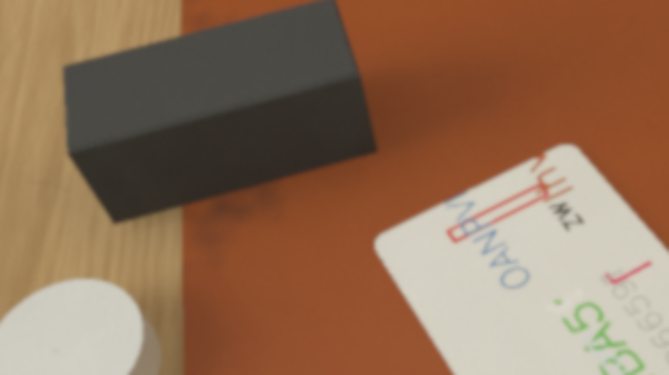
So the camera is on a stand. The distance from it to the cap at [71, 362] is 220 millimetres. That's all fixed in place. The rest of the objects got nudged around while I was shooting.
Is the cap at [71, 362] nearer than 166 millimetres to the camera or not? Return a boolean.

False

